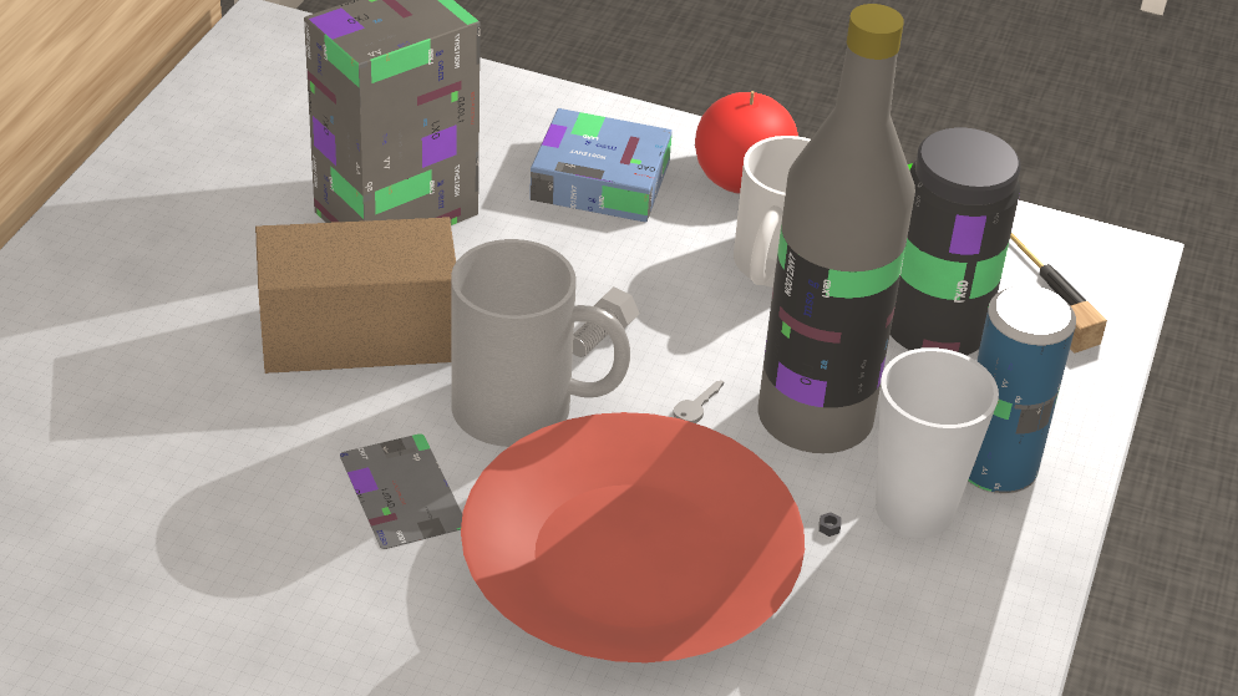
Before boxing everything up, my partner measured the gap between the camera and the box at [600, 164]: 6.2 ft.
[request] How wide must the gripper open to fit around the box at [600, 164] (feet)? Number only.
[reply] 0.4
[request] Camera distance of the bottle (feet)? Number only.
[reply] 5.2
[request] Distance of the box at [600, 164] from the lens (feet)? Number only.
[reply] 6.2
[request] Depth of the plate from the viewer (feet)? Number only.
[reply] 5.3
